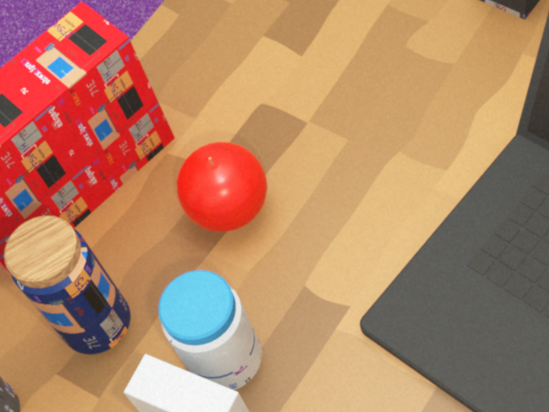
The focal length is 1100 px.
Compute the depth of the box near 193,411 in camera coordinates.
81.5 cm

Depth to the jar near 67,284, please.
85.4 cm

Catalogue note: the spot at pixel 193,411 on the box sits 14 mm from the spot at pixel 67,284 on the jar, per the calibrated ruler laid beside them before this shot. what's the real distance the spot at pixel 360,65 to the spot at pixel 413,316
27.6 cm

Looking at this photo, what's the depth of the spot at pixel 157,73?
110.6 cm

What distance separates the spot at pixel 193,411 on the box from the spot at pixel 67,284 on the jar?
14 mm can't be right. It looks like about 14 cm.

